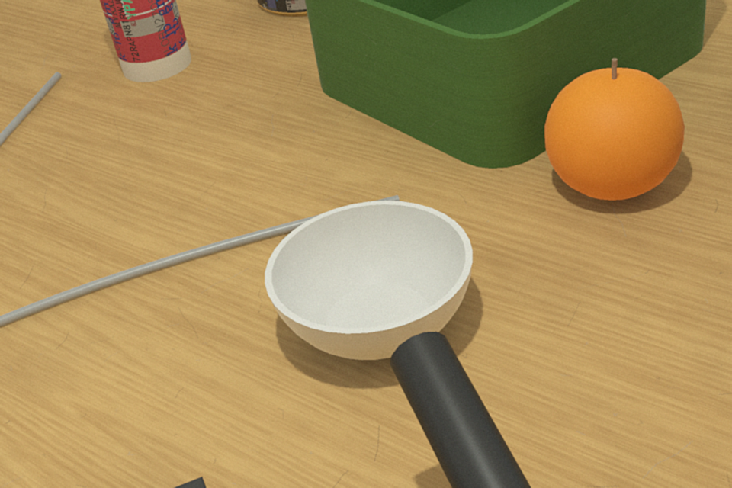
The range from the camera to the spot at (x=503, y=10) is 68.7 centimeters.
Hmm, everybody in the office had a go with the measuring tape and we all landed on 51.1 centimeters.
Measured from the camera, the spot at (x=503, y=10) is 51.1 centimeters away.
